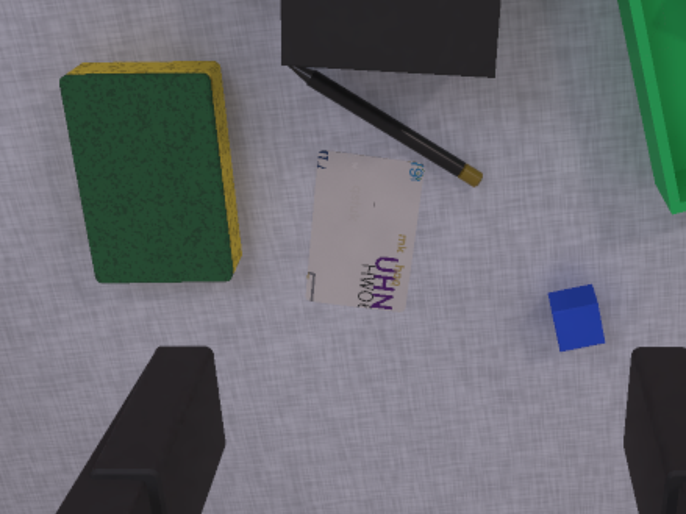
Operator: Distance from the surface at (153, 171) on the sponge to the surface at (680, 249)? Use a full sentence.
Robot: Measured point to point, the surface at (153, 171) on the sponge and the surface at (680, 249) are 27 centimeters apart.
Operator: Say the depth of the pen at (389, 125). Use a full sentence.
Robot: The depth at the pen at (389, 125) is 48.6 centimeters.
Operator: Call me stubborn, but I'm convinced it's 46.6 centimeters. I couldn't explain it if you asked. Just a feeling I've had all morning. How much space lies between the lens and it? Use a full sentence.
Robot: The depth at the pen at (389, 125) is 48.6 centimeters.
